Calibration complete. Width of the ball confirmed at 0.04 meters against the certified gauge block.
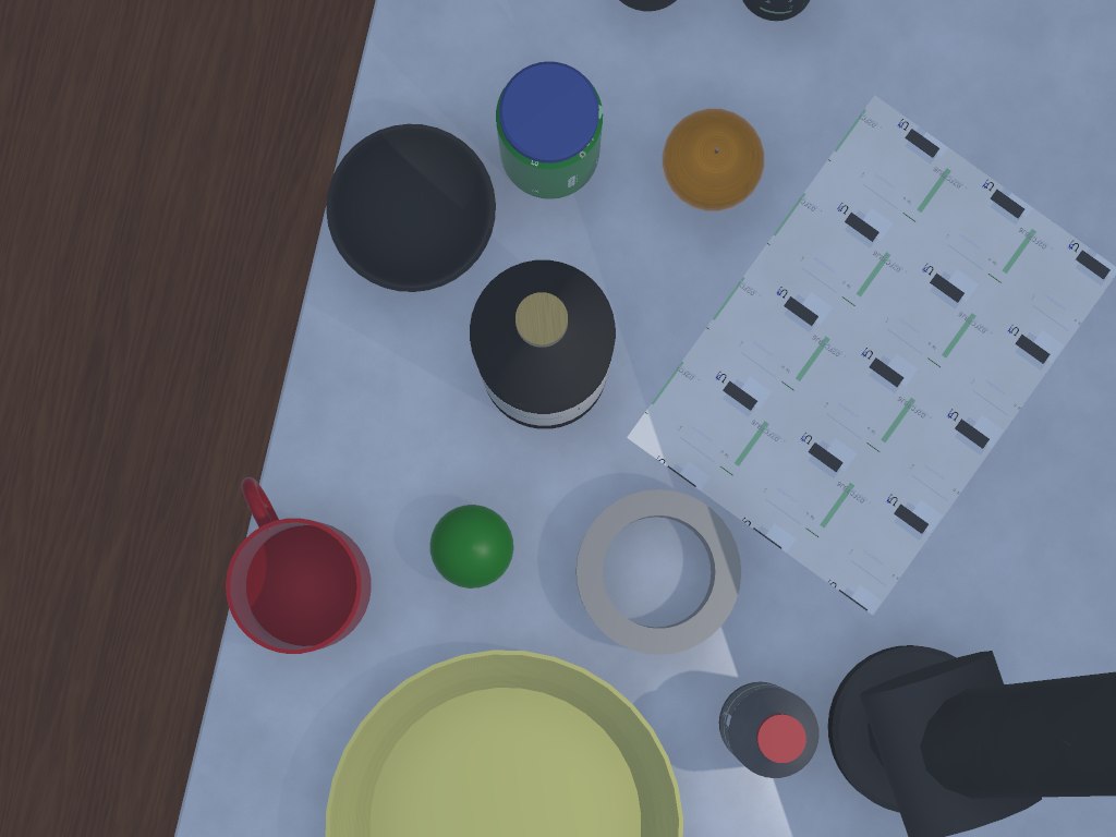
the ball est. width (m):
0.04
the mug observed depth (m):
1.21
